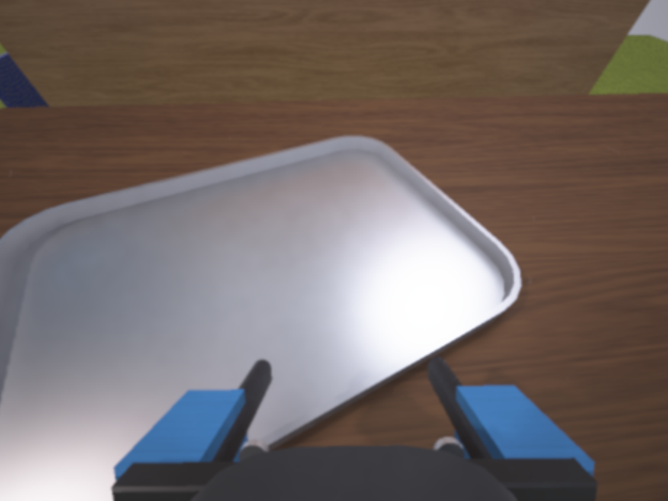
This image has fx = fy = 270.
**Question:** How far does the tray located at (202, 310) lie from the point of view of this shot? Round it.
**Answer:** Estimated at 18 centimeters.

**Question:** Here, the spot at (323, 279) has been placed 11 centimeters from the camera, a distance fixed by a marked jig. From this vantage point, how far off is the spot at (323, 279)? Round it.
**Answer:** Depth: 11 centimeters.

